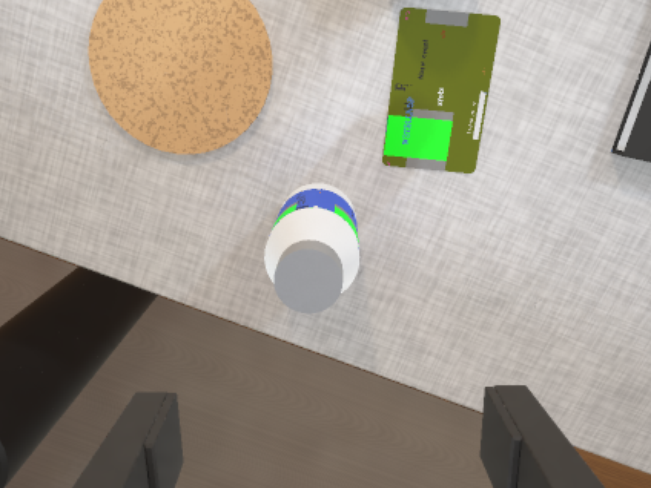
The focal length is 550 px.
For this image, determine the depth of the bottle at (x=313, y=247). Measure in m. The camera is 0.235 meters from the bottle at (x=313, y=247).
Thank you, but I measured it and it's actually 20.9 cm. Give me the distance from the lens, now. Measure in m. The camera is 0.209 meters from the bottle at (x=313, y=247).
